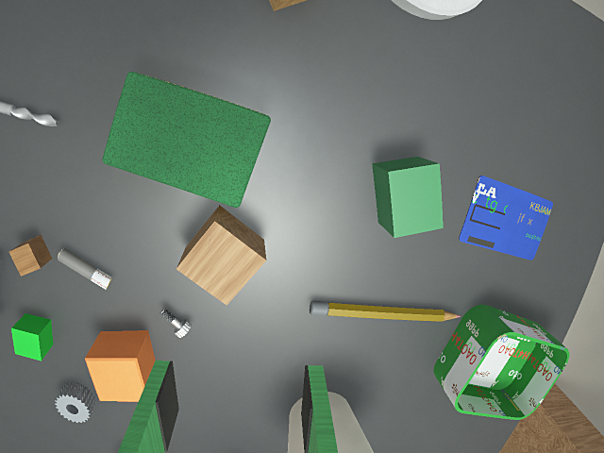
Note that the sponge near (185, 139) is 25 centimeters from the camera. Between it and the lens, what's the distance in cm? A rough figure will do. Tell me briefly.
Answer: It's 25 centimeters away.
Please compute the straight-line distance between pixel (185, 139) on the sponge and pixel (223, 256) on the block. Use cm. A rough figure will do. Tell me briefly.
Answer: I get 8 centimeters.
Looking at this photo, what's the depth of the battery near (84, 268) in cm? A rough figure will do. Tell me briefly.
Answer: That's 29 centimeters.
